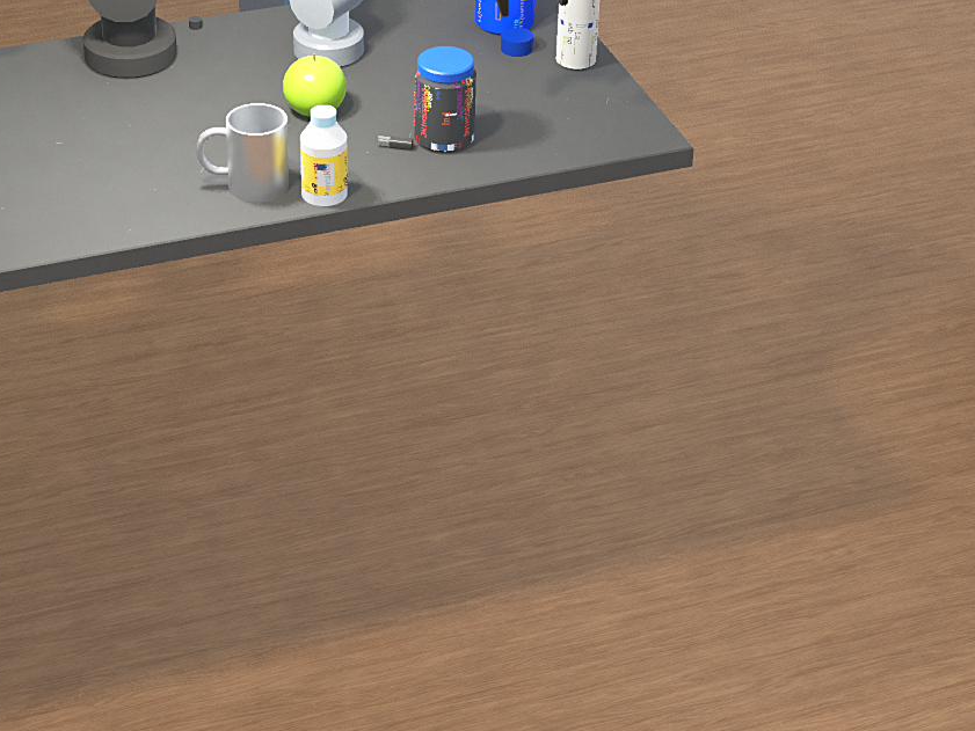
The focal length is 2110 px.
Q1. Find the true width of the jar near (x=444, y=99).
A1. 0.07 m

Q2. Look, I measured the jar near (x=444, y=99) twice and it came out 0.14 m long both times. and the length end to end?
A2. 0.14 m.

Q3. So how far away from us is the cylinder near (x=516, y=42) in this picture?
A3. Depth: 3.03 m.

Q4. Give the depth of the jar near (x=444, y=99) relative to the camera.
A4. 2.77 m from the camera.

